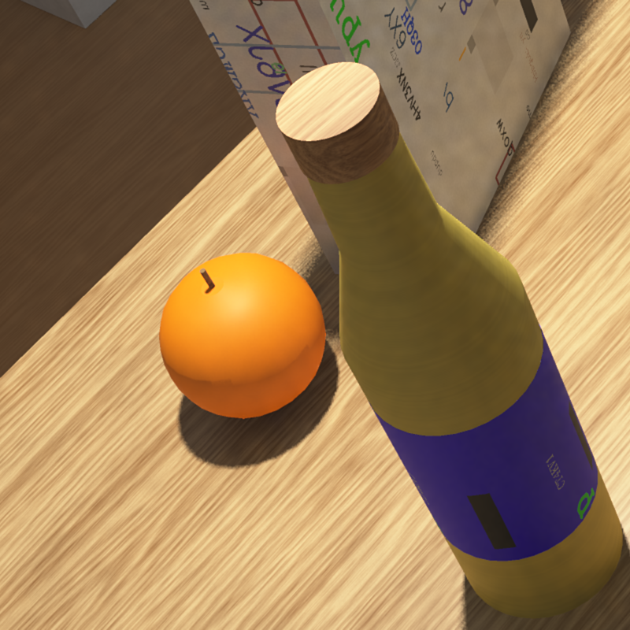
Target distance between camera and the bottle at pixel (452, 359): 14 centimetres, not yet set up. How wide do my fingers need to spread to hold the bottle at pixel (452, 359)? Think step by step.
Depth ≈ 49.8 cm
Endpoints: (358, 382), (528, 297)
Apparent size = √((528 − 358)² + (382 − 297)²) = 190 px
Focal length ≈ 1630 px
True size = depth × apparent size ÷ focal length = 49.8 × 190 ÷ 1630 = 5.8 cm
